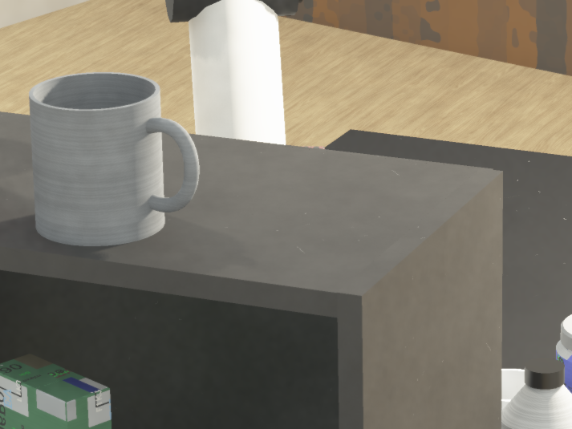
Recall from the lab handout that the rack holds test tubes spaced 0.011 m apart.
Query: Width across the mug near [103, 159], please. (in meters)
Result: 0.11
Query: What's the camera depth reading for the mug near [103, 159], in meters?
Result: 1.92
